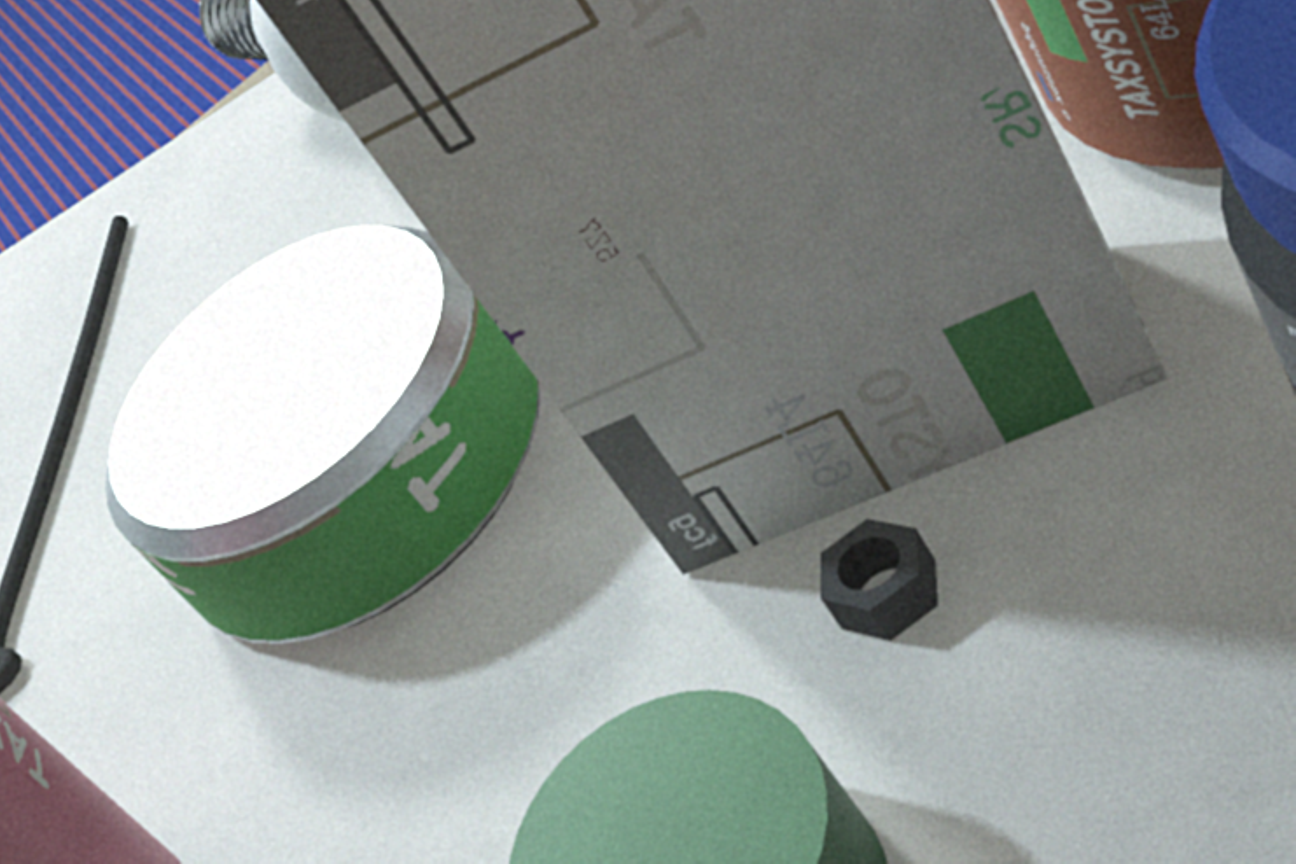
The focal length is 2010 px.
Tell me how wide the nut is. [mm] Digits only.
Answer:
18
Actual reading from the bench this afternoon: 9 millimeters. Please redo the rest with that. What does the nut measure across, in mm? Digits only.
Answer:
9
